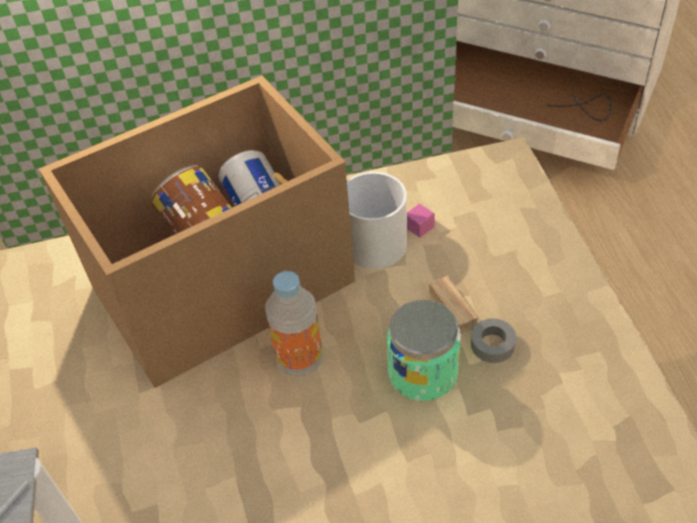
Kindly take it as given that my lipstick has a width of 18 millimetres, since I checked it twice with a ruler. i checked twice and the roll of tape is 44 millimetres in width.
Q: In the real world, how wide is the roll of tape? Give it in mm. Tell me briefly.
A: Edge to edge, the roll of tape spans 44 millimetres.
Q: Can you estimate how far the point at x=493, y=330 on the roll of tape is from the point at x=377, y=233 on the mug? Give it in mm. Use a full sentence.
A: The Euclidean distance from the point at x=377, y=233 on the mug to the point at x=493, y=330 on the roll of tape measures 157 millimetres.
